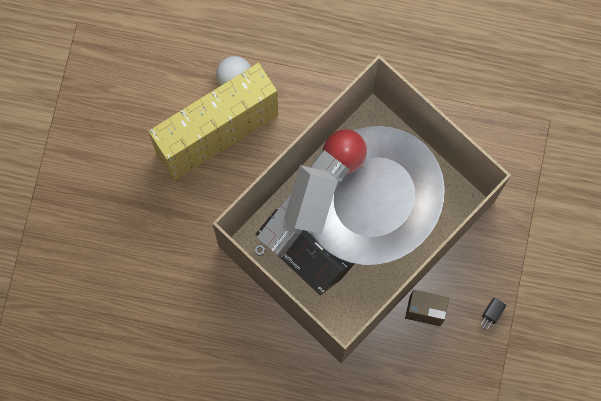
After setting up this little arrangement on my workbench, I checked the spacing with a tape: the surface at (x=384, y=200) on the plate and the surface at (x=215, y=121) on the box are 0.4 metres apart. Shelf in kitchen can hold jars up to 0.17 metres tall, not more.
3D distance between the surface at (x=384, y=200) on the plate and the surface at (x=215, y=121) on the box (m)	0.4
